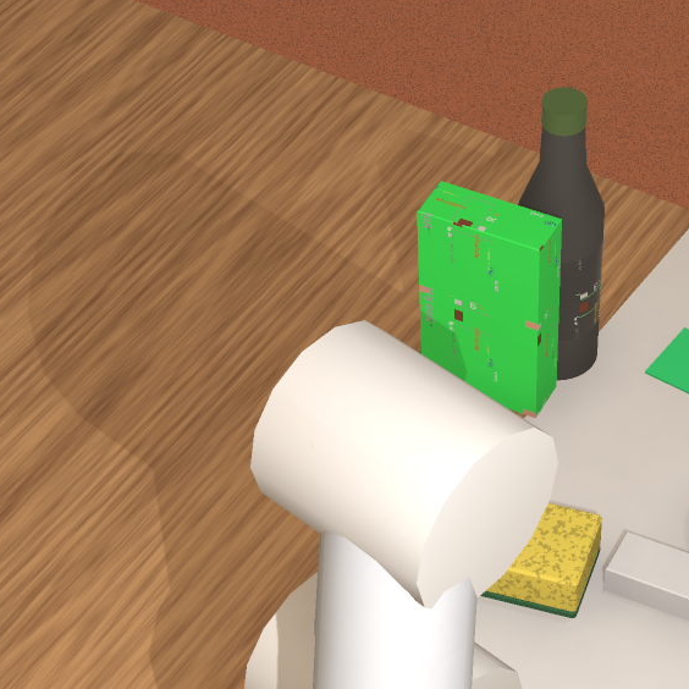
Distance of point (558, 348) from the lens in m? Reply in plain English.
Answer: Looks like 1.57m.
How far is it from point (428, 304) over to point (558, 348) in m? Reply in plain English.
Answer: About 0.1m apart.
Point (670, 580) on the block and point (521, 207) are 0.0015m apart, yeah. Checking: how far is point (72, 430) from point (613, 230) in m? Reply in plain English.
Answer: Close to 0.45m.
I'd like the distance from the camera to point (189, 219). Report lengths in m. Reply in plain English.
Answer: It's 1.74m away.
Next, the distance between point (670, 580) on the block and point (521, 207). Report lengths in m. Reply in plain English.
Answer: I think there's been a mix-up: it looks like 0.27m, not 0.0015m.
